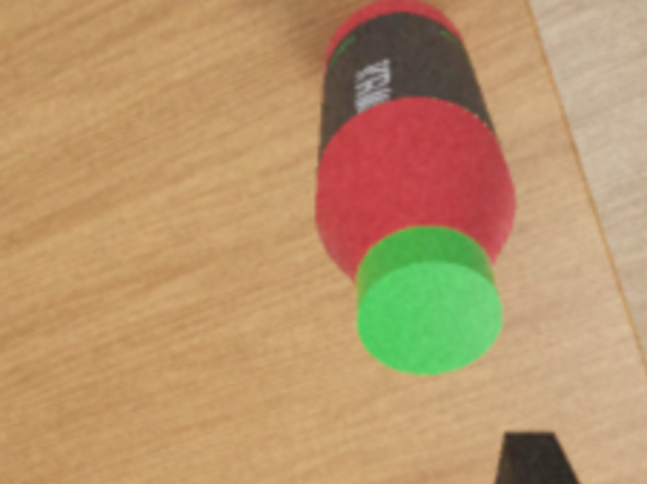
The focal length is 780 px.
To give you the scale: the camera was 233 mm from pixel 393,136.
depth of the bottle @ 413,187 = 222 mm
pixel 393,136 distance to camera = 233 mm
